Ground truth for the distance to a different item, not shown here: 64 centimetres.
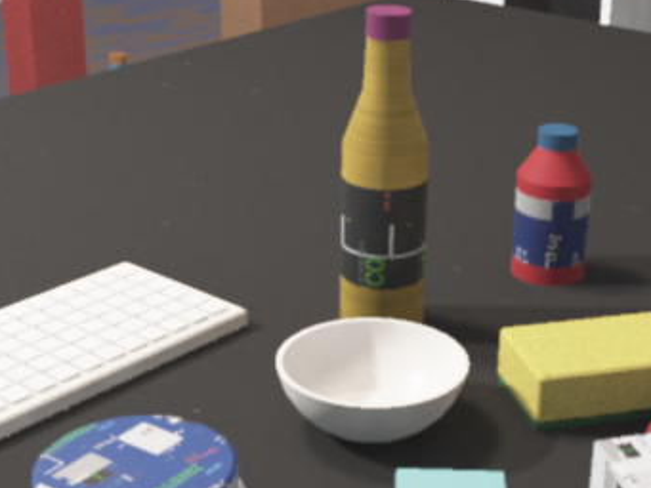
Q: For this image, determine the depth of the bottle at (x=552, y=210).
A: ~104.4 centimetres
